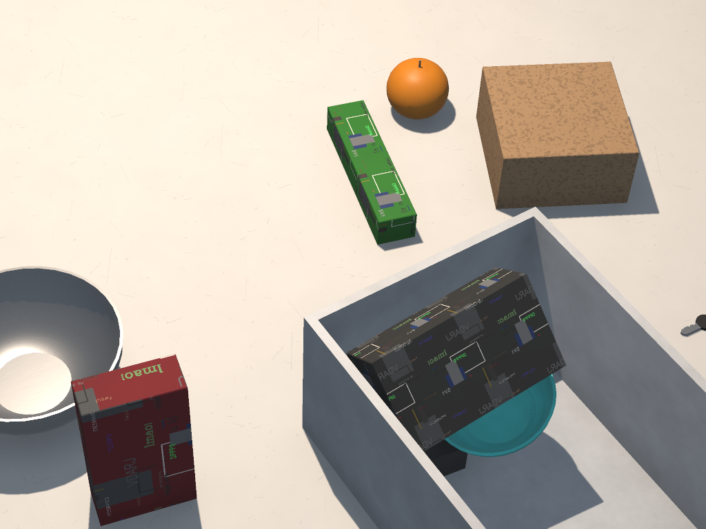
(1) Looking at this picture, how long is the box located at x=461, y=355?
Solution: 17 centimetres
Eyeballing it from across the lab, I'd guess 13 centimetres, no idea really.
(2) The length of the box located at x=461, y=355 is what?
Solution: 17 centimetres
